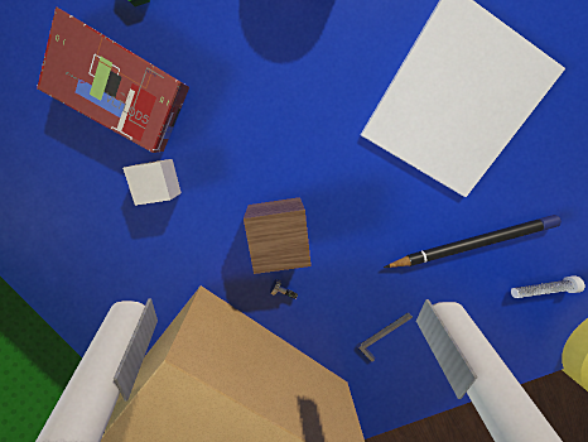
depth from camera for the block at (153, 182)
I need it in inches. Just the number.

7

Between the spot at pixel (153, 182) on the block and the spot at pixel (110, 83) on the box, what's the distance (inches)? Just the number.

2.2

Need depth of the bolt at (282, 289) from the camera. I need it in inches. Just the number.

8.6

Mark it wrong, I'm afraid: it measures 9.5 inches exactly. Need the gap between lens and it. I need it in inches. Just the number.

9.5

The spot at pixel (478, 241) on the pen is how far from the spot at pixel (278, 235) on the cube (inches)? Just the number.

6.3

